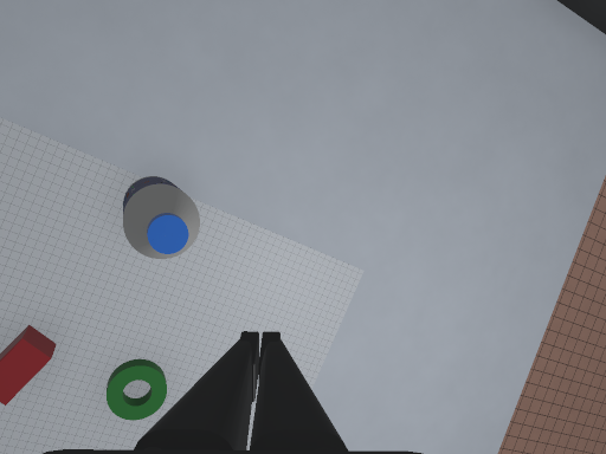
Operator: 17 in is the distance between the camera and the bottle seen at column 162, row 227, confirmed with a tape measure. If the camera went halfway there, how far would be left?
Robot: 8.5 in
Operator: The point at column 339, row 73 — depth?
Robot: 28.2 in
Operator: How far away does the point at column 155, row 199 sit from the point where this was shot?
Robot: 18.7 in
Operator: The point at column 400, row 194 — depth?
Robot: 30.8 in
